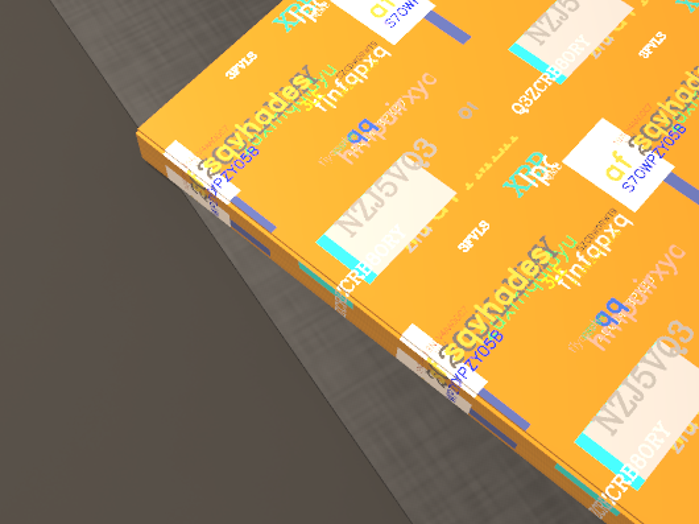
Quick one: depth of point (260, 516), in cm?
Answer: 25.8 centimeters or so.
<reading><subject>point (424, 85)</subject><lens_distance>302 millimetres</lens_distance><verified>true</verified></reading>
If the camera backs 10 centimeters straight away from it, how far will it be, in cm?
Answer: That would be 40.2 centimeters.
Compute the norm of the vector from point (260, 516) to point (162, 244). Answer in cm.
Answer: I get 8.1 centimeters.
